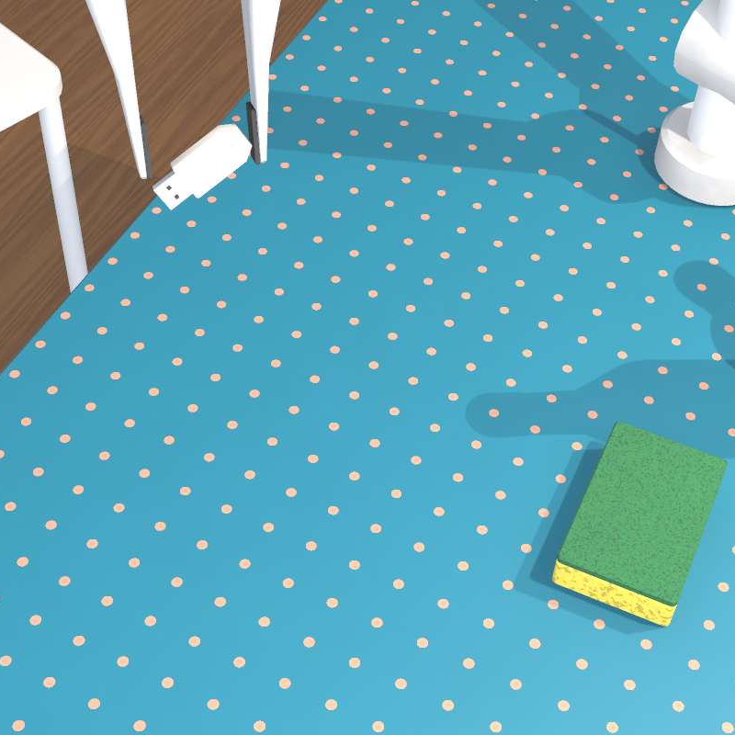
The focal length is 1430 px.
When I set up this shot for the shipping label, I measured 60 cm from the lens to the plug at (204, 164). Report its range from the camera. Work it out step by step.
Distance from the camera = 60.0 cm, as given
There's nothing to calculate: the depth is 60.0 cm.
